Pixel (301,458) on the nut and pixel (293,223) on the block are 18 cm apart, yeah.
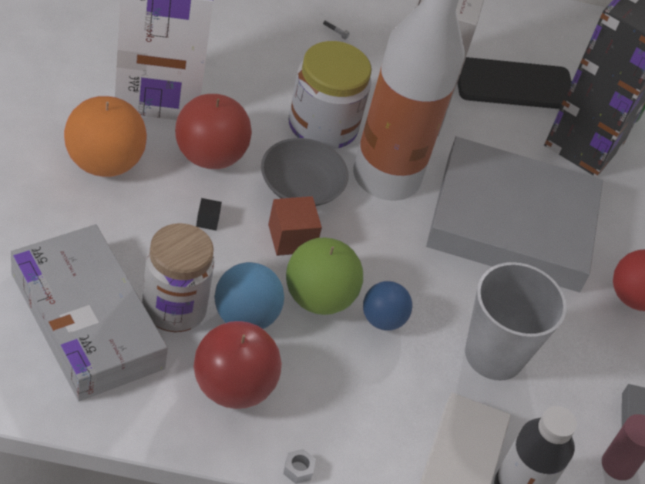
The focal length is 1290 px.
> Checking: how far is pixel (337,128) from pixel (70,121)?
20.4 cm
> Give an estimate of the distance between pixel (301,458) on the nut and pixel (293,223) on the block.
Straight line: 18 cm.
